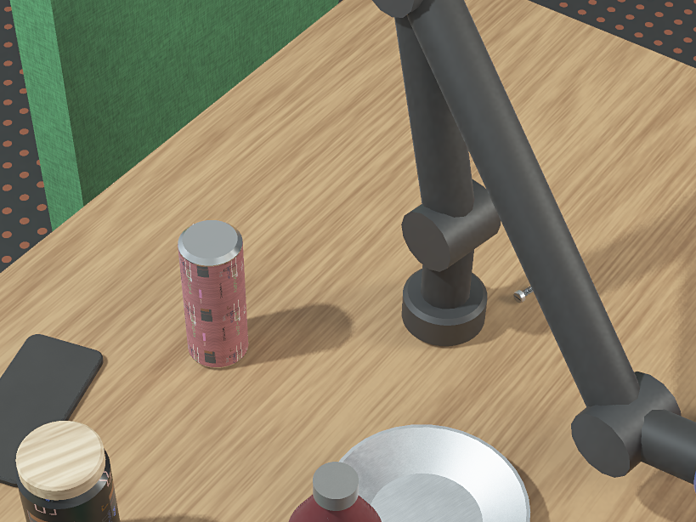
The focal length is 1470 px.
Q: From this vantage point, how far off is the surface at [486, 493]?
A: 1.17 meters or so.
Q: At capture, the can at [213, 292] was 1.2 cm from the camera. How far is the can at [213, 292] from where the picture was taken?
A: It looks closer to 1.198 meters, so I'd double-check that 1.2 cm.
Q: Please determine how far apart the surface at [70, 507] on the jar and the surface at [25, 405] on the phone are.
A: They're about 0.223 meters apart.
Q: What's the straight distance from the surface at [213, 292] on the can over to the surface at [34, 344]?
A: 0.188 meters
